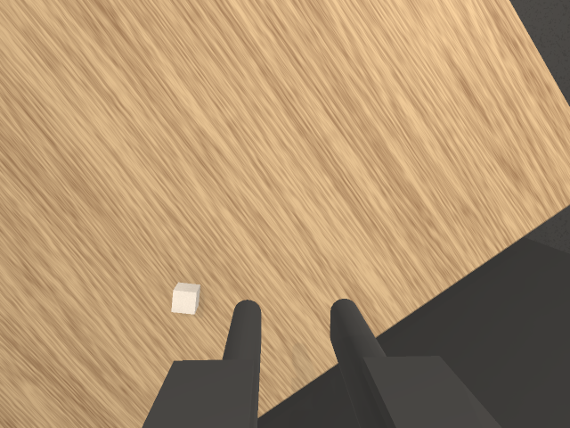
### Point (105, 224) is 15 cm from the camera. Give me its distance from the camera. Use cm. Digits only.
15

